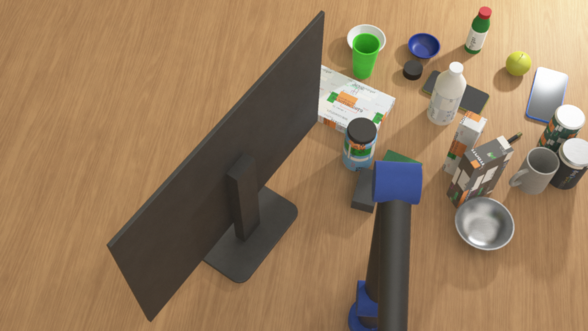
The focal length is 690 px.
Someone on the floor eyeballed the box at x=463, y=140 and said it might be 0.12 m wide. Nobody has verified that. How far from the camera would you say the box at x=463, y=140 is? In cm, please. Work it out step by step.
Actual size ≈ 4.6 cm
Endpoints: (453, 139), (473, 148)
Size in pixels = √((473 − 453)² + (148 − 139)²) = 22 px
Depth = focal length × actual size / size in pixels = 690 × 4.6 / 22 = 144.3 cm
